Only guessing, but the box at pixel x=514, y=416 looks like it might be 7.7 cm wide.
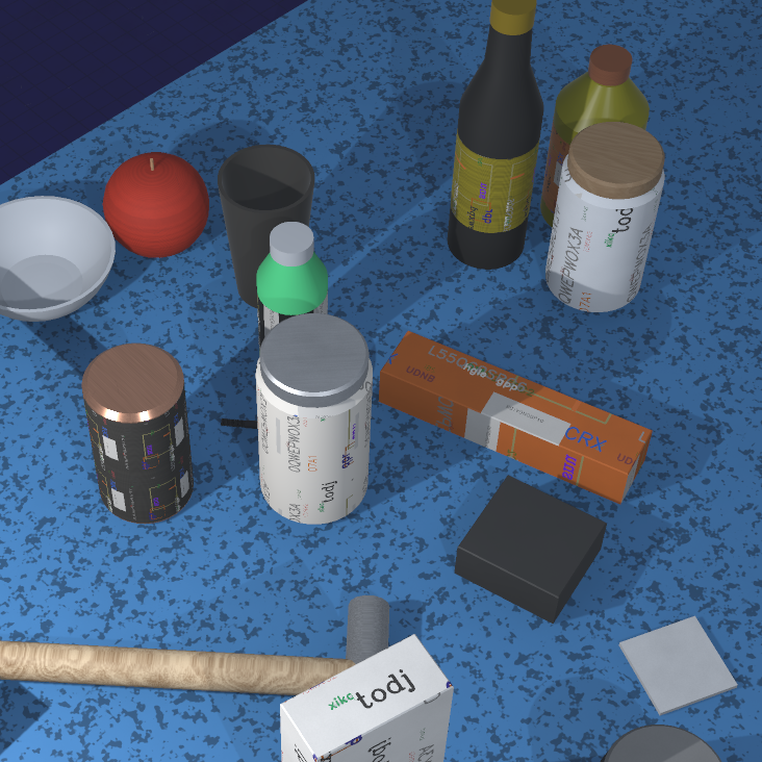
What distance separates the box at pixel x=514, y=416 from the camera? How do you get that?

True size ≈ 5.4 cm
Edge pixels: (497, 451), (527, 380)
Apparent size = sqrt((527 - 497)^2 + (451 - 380)^2) = 77 px
Focal length ≈ 1710 px
Distance = focal length * true size / apparent size = 1710 * 5.4 / 77 = 119.9 cm
